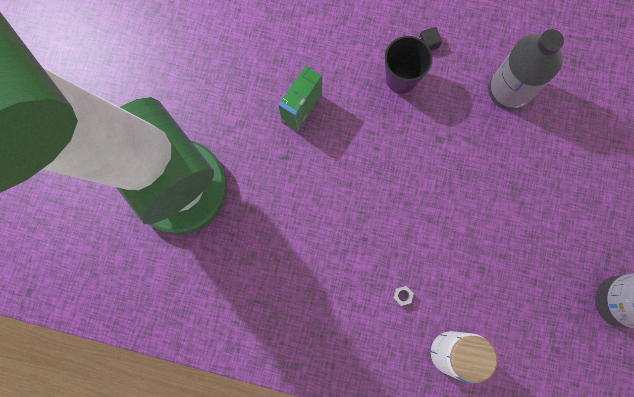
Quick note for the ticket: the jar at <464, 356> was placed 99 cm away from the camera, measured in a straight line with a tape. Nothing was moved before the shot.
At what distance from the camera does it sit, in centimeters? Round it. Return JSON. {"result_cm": 99}
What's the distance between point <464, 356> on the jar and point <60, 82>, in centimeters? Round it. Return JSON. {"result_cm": 72}
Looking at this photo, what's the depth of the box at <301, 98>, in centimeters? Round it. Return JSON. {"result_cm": 115}
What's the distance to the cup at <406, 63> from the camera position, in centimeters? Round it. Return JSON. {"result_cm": 126}
